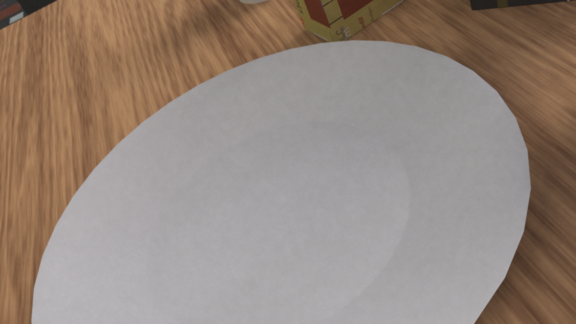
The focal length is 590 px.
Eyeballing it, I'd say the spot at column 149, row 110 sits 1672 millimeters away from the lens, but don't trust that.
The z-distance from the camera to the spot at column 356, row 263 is 220 millimeters.
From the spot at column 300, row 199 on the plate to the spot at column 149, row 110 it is 149 millimeters.
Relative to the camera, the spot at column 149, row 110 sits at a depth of 364 millimeters.
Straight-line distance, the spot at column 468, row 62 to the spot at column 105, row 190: 189 millimeters.
